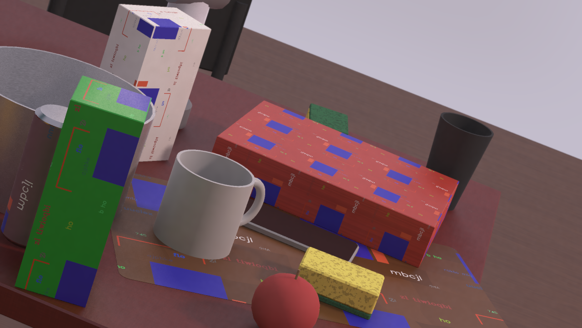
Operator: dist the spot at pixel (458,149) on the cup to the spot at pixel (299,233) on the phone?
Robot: about 1.1ft
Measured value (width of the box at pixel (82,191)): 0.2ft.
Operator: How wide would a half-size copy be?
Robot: 0.1ft
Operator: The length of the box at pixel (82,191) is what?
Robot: about 0.6ft
